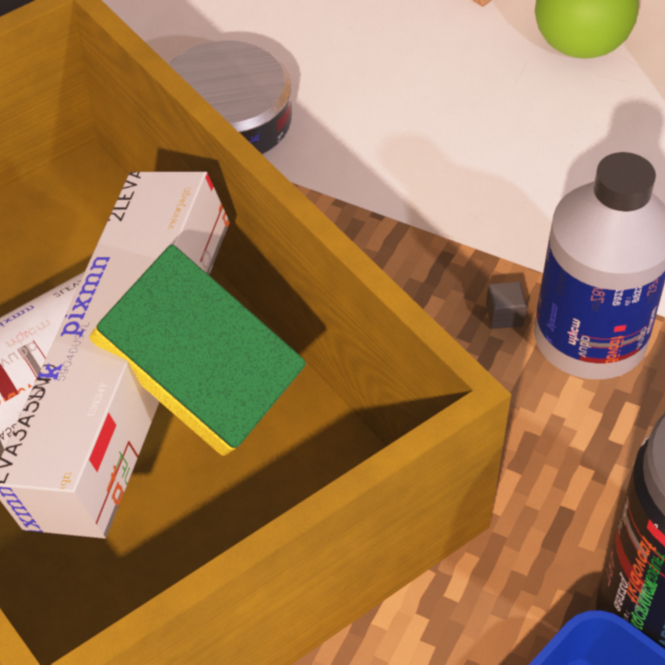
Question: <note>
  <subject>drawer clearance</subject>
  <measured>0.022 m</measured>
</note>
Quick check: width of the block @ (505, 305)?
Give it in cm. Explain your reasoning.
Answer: Distance ≈ 89.1 cm
Endpoints: (487, 306), (525, 303)
Span in pixels = √((525 - 487)² + (306 - 303)²) = 38 px
Focal length ≈ 1560 px
Physical span = distance · span in pixels / focal length = 89.1 · 38 / 1560 = 2.2 cm
